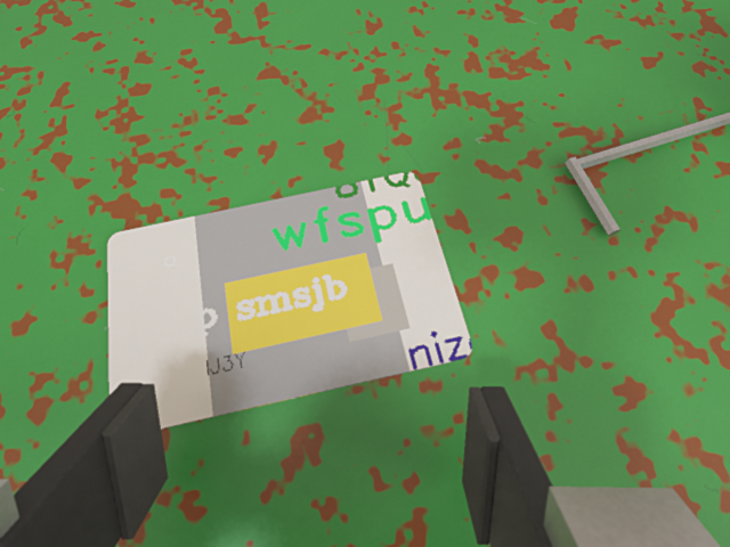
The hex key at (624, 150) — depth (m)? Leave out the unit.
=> 0.132
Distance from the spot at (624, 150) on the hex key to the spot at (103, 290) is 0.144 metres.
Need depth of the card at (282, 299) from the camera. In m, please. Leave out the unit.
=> 0.121
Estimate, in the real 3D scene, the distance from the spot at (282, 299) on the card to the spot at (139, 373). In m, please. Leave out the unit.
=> 0.038
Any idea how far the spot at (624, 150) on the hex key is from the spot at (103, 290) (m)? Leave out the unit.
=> 0.144
